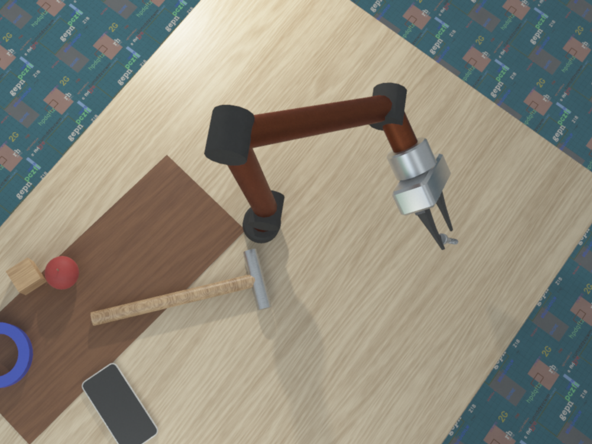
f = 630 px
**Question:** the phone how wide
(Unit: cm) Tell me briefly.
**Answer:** Looks like 7 cm.

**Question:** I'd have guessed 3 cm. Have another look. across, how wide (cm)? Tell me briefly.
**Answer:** Roughly 7 cm.

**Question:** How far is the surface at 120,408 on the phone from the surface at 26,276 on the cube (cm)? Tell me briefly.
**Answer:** I get 29 cm.

